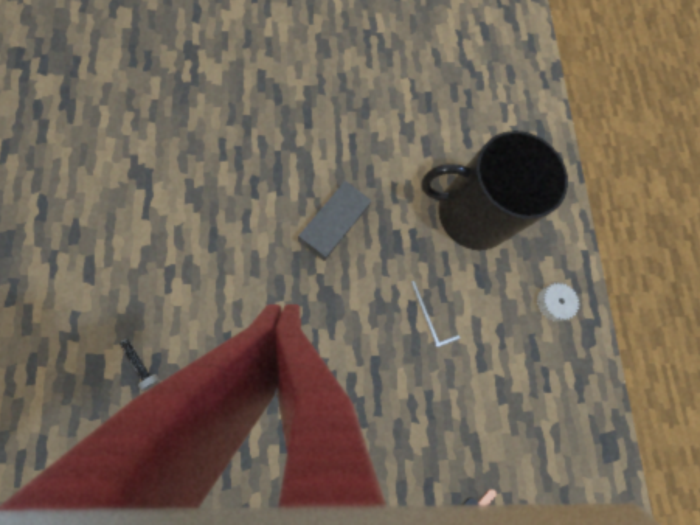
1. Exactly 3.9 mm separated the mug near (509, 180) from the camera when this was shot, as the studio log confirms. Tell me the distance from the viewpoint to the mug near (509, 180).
That 3.9 mm doesn't fit this picture. I'd estimate 519 mm.
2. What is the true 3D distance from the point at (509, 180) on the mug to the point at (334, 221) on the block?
207 mm.
